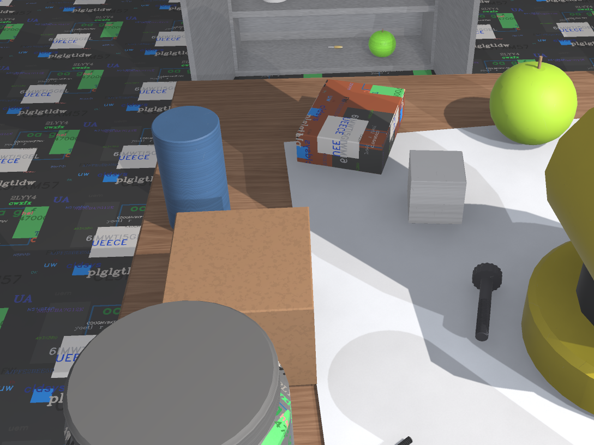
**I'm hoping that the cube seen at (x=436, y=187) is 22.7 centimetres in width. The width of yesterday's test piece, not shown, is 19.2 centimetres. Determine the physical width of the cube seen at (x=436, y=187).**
~4 centimetres.

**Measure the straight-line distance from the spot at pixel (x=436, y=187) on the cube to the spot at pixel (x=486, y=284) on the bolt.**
~8.3 centimetres.

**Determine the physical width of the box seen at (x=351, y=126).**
~7.6 centimetres.

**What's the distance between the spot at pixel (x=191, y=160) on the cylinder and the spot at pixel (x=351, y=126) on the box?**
~14.9 centimetres.

